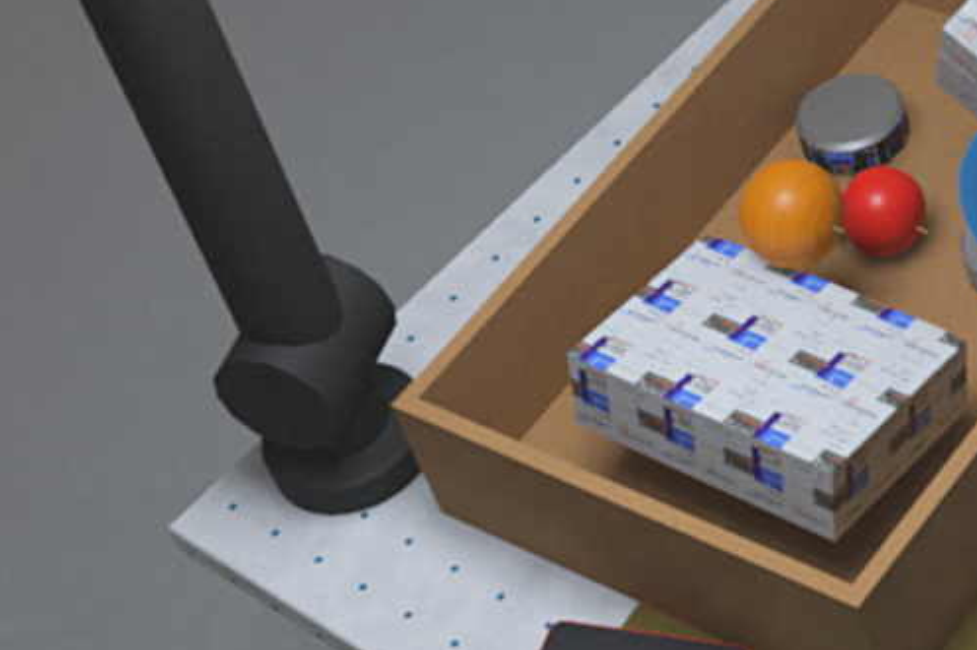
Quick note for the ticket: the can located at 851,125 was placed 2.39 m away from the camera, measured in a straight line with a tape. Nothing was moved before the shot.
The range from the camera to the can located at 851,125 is 2.39 m.
